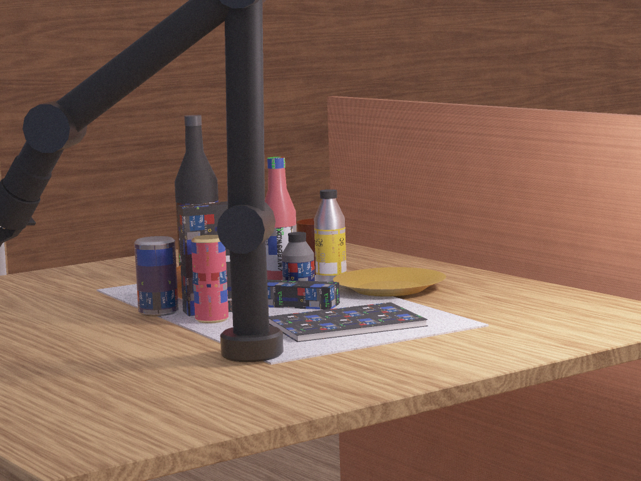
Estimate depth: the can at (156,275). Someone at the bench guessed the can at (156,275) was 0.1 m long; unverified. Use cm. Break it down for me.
Physical size: about 12.8 cm
Edge pixels: (154, 236), (158, 315)
Size in the image = sqrt((158 - 154)^2 + (315 - 236)^2) = 79 px
Focal length: about 1470 px
Distance from the camera = focal length * physical size / size in the image = 1470 * 12.8 / 79 = 238.2 cm
